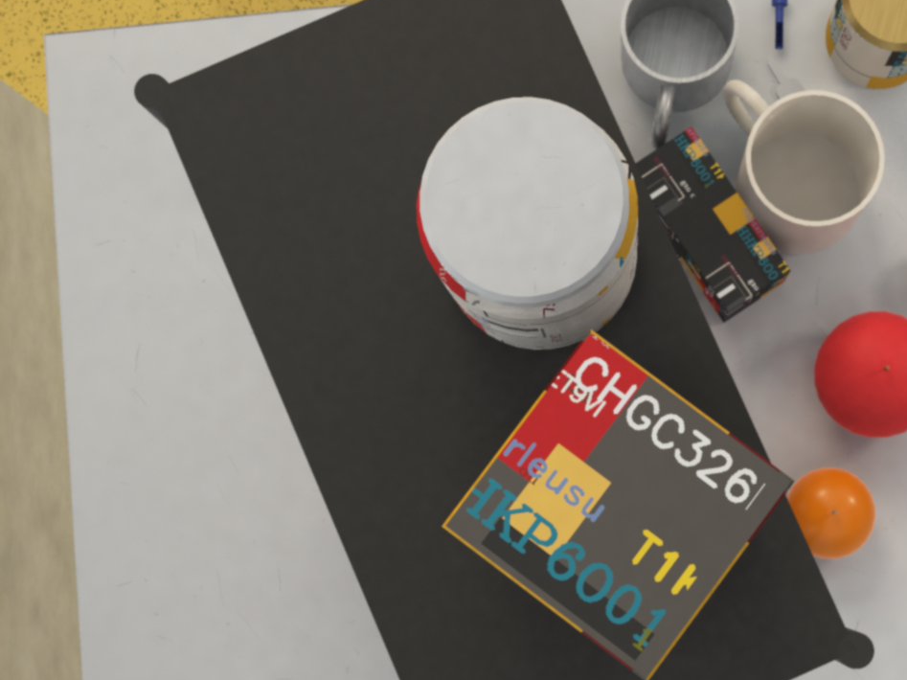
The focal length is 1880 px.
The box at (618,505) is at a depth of 0.536 metres.
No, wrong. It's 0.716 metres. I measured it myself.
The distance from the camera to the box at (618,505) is 0.716 metres.
